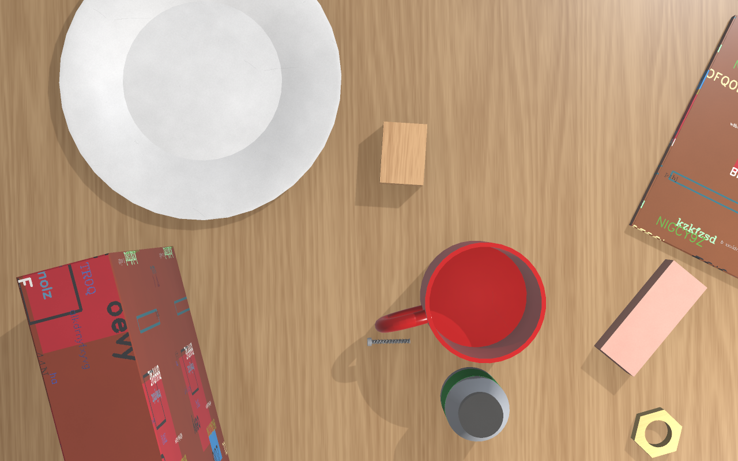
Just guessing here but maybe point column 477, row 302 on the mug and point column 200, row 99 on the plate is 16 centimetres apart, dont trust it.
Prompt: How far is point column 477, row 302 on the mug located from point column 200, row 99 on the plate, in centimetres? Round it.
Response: 26

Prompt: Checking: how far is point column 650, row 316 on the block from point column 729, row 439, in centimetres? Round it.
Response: 12

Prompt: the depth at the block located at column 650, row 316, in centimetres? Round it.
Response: 115

